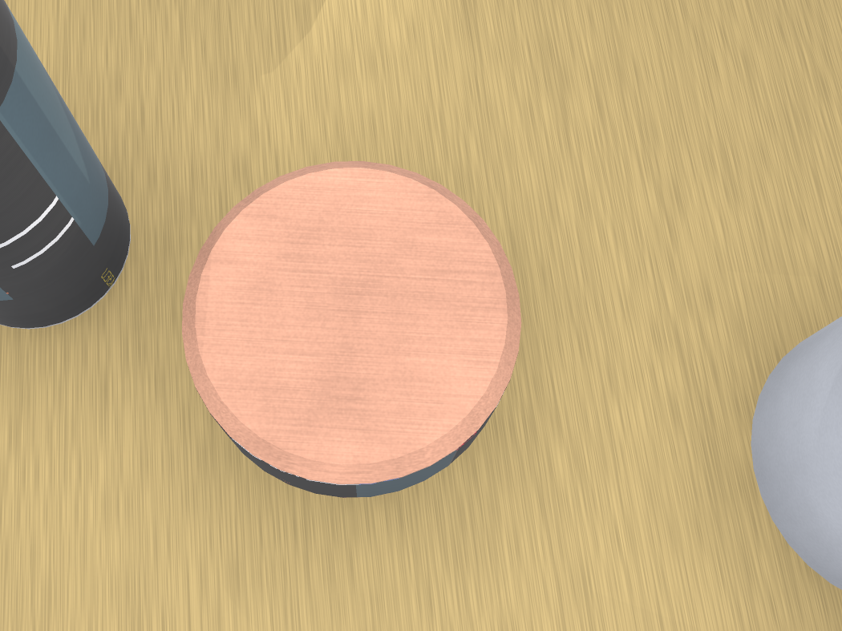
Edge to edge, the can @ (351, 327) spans 8 cm.
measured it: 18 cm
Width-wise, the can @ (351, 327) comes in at 18 cm.
